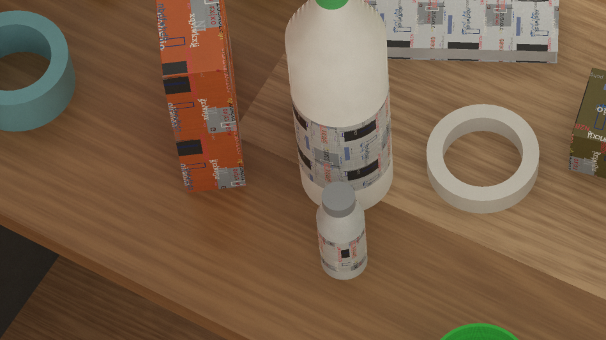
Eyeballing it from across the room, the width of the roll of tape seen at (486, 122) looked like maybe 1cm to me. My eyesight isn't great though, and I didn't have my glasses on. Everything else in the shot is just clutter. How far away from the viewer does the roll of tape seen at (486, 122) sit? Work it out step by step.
Actual size ≈ 10.5 cm
Opposite edges: (426, 158), (538, 158)
Size in the image = 538 − 426 = 112 px
Focal length ≈ 2290 px
Distance from the camera = focal length × actual size / size in the image = 2290 × 10.5 / 112 = 214.7 cm
